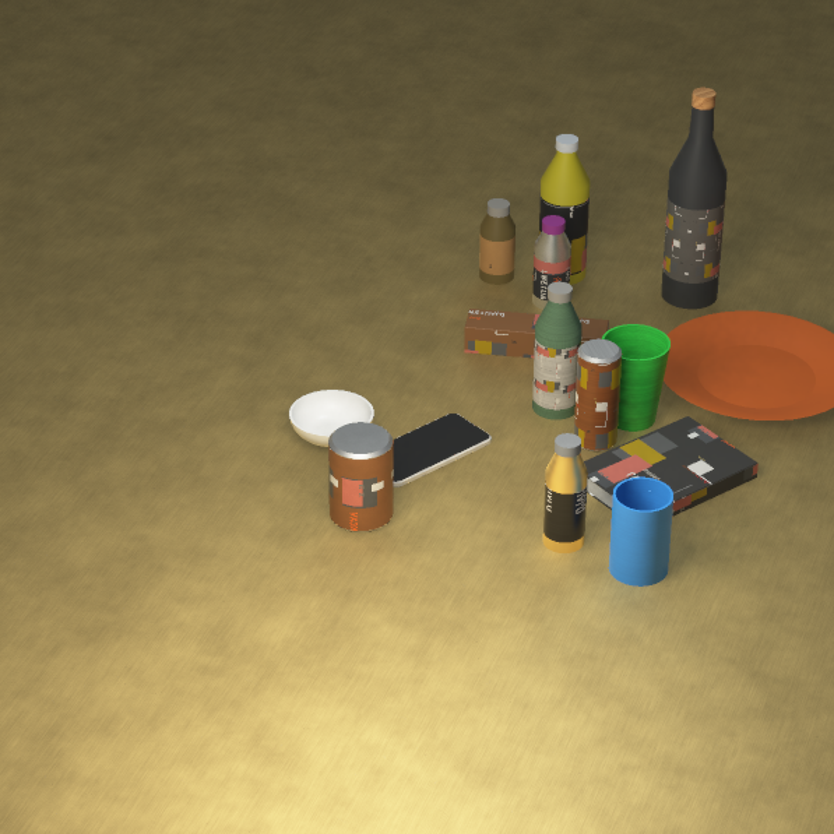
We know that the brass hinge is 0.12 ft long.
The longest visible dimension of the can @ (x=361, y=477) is 0.4 ft.
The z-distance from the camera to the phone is 10.3 ft.
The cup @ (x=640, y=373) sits 10.3 ft from the camera.
